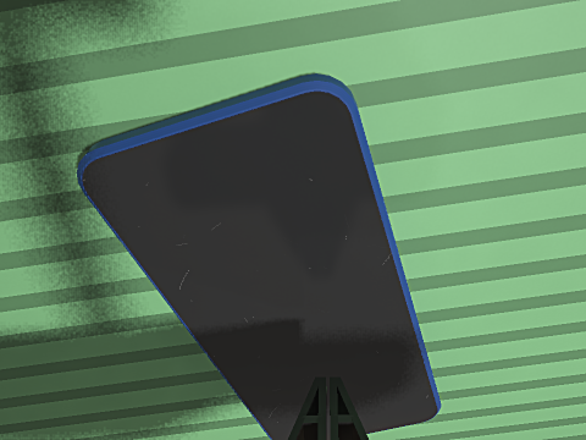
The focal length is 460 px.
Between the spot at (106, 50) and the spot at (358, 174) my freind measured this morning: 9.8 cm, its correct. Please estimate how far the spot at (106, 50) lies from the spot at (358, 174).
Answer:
9.8 cm
